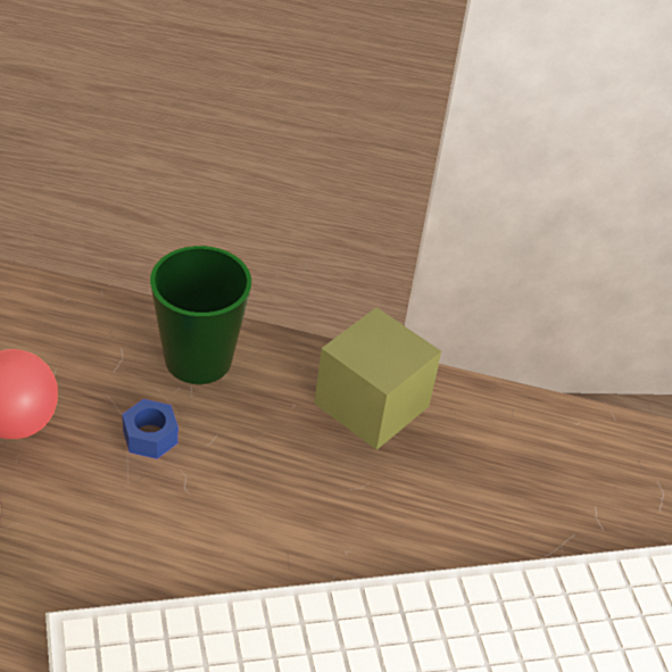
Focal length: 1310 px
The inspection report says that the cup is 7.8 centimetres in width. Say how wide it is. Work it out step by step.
Physical size ≈ 7.8 cm (as stated)
There's nothing to calculate: the width is 7.8 cm.
